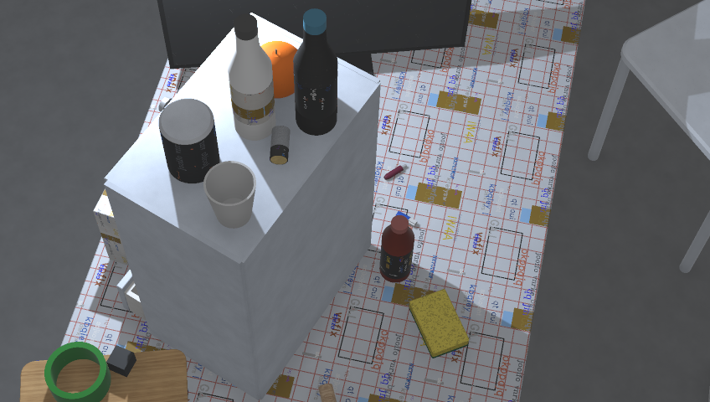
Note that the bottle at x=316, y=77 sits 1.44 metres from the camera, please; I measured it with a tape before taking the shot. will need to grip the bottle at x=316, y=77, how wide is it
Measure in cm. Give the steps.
Distance = 144.0 cm (given)
Edges: (294, 72), (336, 72)
Size in the image = 336 − 294 = 42 px
Focal length ≈ 1230 px
Physical size = distance × size in the image ÷ focal length = 144.0 × 42 ÷ 1230 = 4.9 cm
